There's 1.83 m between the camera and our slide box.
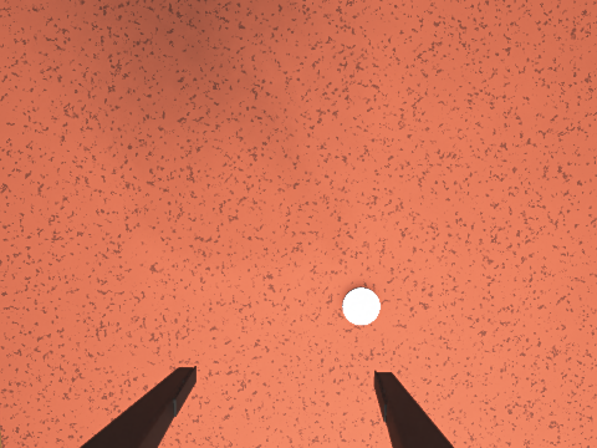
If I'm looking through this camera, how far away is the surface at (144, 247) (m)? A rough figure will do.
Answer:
0.22
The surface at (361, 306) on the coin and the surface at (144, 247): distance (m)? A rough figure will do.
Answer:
0.14
